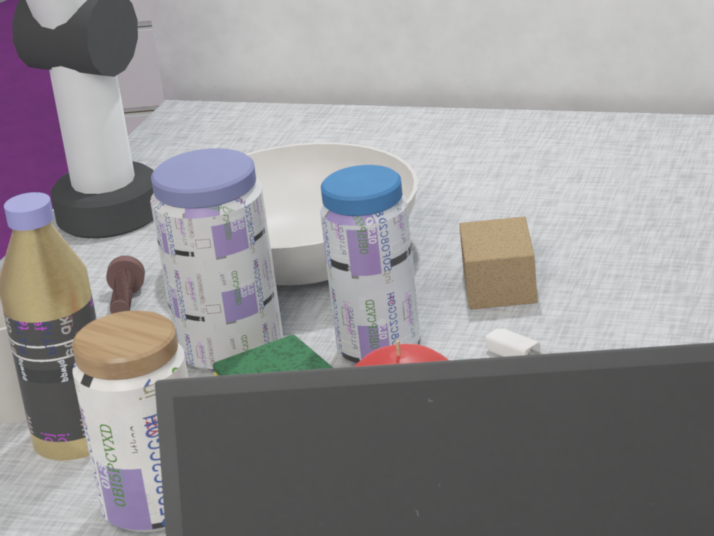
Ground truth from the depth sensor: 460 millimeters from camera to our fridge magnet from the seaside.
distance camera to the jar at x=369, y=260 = 1257 millimeters
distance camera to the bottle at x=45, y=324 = 1187 millimeters
